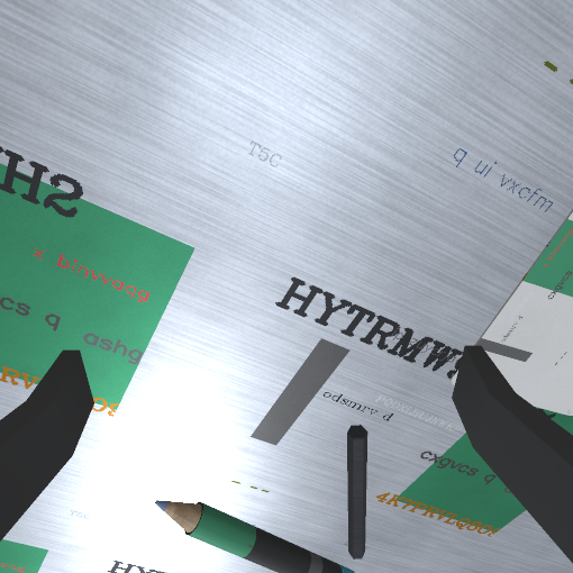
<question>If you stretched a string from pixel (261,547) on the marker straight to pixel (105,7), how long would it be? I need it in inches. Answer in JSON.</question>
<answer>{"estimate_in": 8}</answer>
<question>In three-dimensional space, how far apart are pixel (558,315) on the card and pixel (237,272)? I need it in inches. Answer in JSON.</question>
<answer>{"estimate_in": 4}</answer>
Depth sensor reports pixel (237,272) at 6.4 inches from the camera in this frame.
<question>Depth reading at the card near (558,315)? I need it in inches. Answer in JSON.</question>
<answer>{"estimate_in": 6.8}</answer>
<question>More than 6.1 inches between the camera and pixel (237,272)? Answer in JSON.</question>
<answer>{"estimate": true}</answer>
